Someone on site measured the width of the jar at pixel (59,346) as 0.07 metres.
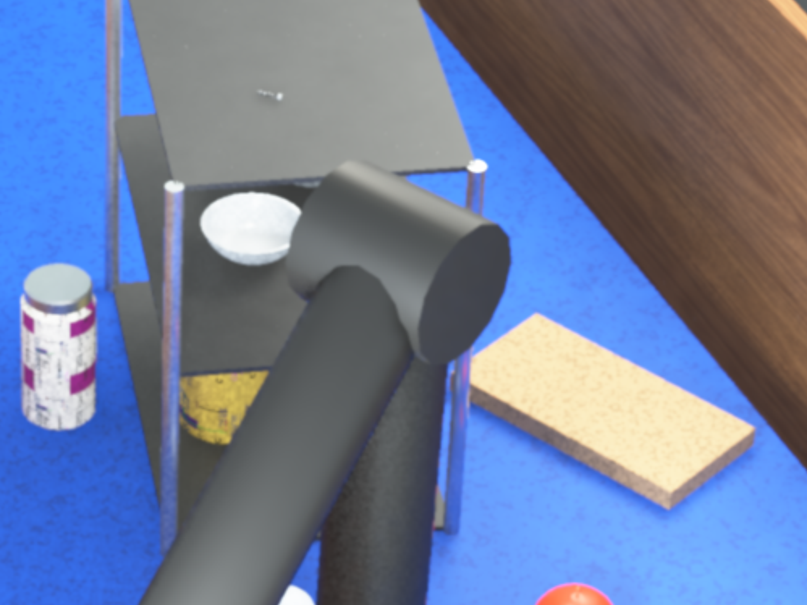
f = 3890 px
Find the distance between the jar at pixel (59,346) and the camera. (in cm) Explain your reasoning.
True size = 7.0 cm, as given
Endpoints: (21, 346), (94, 346)
Size in pixels = 94 - 21 = 73 px
Distance = focal length · true size / size in pixels = 3890 · 7.0 / 73 = 373.0 cm
